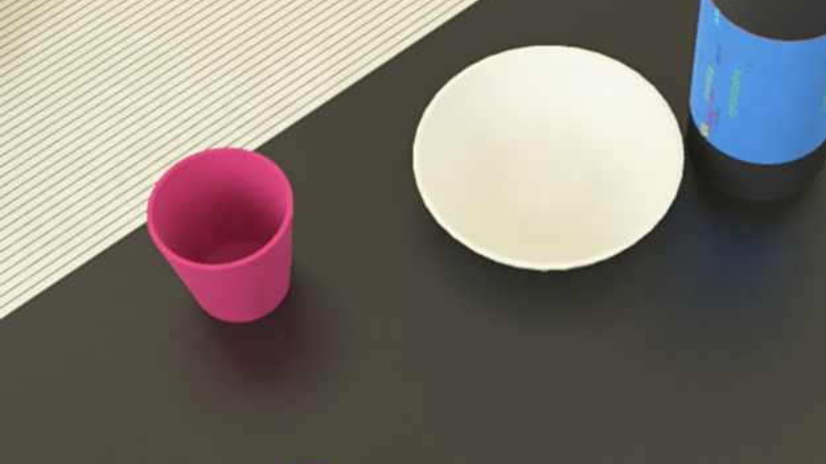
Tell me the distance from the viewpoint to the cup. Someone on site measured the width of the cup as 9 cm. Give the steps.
Physical span: about 9.0 cm (given)
Endpoints: (151, 235), (291, 235)
Apparent span = 291 - 151 = 140 px
Focal length: about 1720 px
Depth = focal length * physical span / apparent span = 1720 * 9.0 / 140 = 110.6 cm
